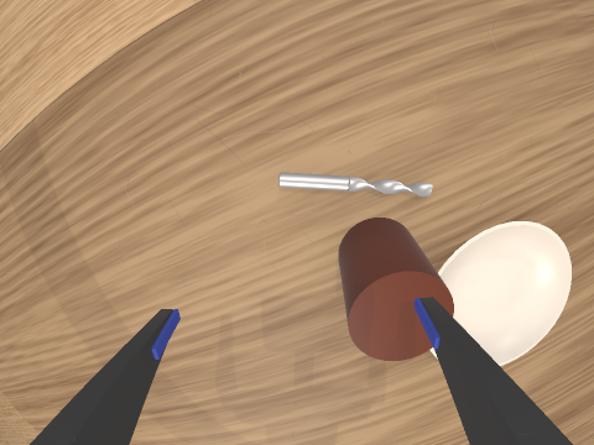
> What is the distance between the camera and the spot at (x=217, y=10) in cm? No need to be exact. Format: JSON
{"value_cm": 20}
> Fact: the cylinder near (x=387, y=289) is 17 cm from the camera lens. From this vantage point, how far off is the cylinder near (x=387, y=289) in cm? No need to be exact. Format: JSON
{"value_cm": 17}
